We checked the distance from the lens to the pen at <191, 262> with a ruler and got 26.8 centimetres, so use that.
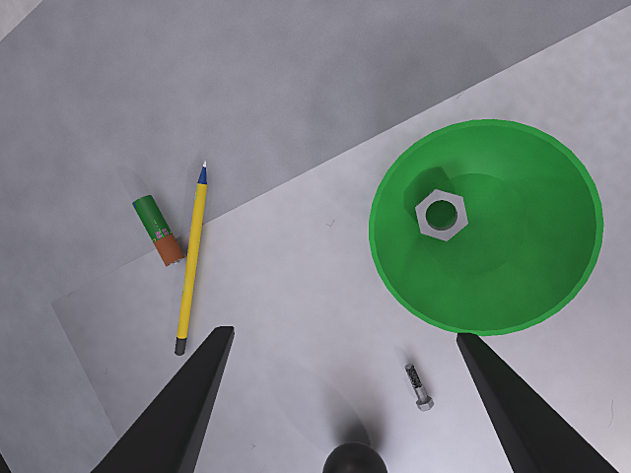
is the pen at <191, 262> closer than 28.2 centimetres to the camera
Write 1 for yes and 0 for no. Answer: 1
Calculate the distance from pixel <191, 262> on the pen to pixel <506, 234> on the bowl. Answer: around 19.1 centimetres
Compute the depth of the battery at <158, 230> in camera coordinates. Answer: around 26.4 centimetres
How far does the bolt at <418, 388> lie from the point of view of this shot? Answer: around 24.1 centimetres
